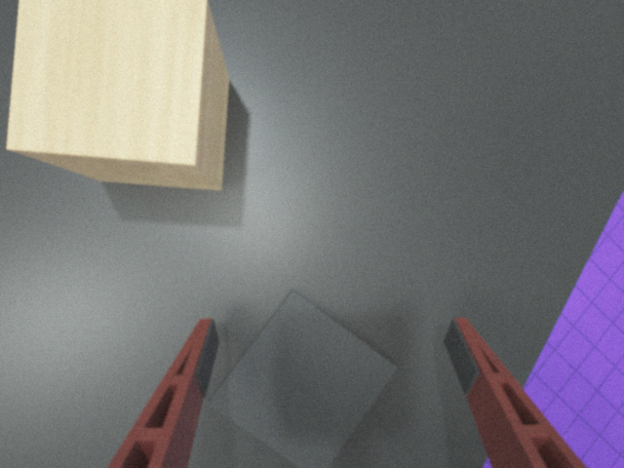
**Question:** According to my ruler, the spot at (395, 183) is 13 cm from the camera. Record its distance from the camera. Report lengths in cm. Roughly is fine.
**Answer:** 13 cm.

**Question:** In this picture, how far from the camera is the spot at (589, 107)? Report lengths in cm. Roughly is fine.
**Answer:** 14 cm.

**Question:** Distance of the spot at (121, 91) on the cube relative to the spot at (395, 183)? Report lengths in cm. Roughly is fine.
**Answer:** 9 cm.

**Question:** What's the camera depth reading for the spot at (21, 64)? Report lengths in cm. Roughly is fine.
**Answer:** 8 cm.

